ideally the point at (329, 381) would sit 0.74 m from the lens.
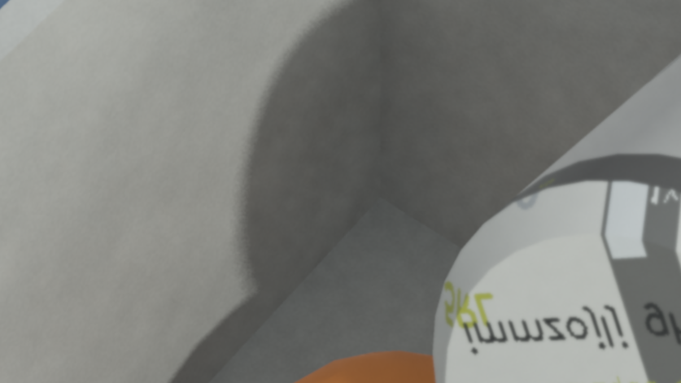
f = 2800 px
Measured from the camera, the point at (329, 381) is 0.551 m away.
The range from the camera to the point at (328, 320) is 0.648 m.
